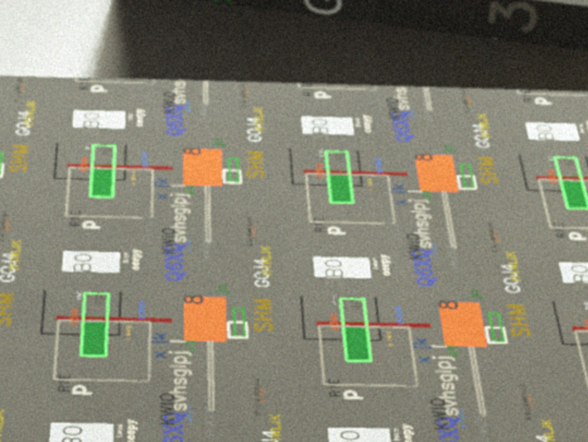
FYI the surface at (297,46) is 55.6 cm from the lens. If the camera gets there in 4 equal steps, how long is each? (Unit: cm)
13.9 cm.

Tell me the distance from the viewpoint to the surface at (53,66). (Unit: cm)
54 cm.

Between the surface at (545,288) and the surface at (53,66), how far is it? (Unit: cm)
16.1 cm.

